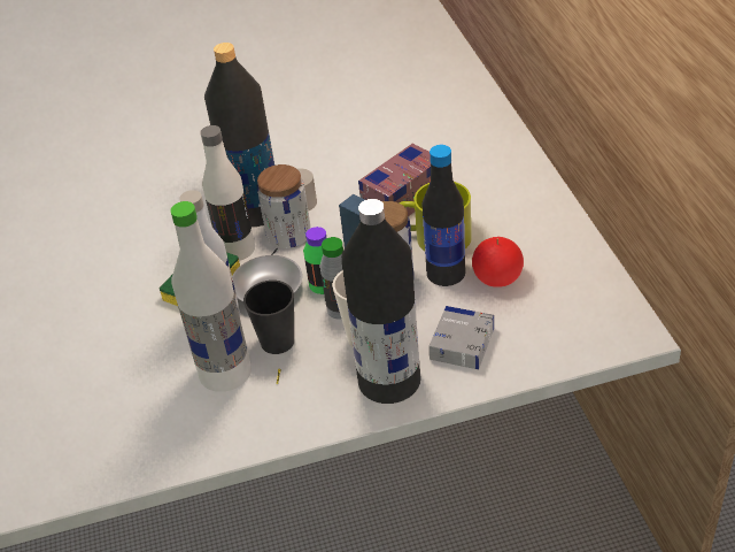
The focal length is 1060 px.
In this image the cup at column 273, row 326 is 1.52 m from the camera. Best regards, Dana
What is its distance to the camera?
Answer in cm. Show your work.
Distance from the camera = 152.0 cm (from the question)
So the depth is 152.0 cm.
